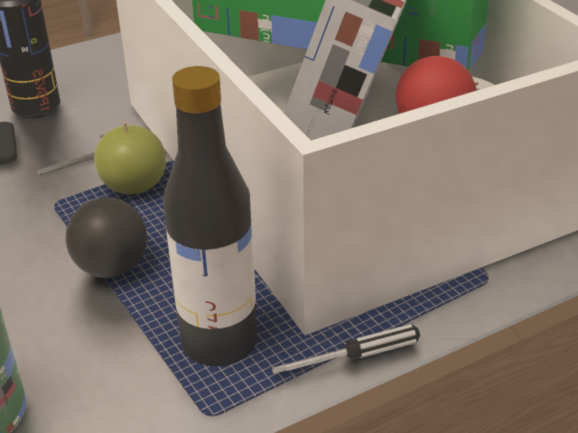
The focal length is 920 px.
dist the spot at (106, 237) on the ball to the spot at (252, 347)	14.7 cm
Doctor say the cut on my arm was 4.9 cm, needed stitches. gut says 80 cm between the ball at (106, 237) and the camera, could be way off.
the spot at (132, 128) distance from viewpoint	85.1 cm
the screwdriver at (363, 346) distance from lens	69.2 cm
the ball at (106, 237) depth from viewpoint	73.6 cm
